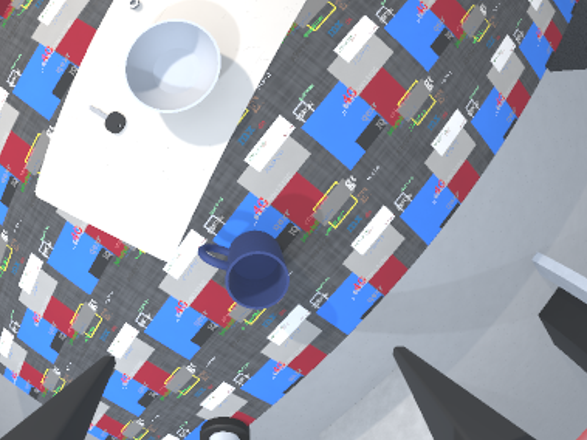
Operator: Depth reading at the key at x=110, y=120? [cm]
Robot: 35
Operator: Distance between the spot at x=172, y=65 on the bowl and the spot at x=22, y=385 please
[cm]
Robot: 62
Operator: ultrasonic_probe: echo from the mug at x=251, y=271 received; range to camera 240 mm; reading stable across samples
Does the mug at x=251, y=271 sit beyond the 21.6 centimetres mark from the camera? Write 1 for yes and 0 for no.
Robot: 1
